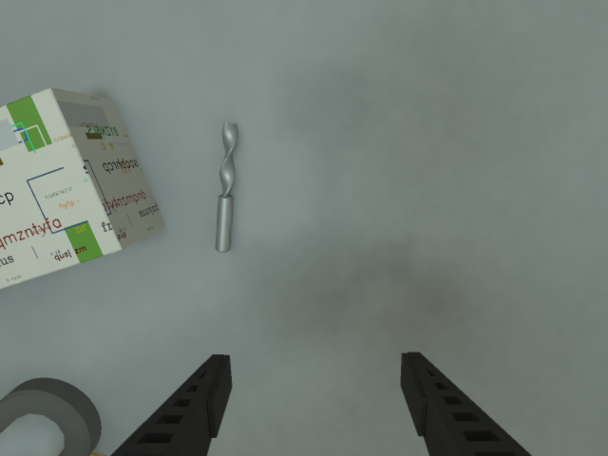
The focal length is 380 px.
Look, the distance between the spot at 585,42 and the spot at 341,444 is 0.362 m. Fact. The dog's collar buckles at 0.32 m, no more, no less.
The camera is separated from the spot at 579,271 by 0.294 m.
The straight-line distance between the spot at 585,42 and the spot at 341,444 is 0.362 m.
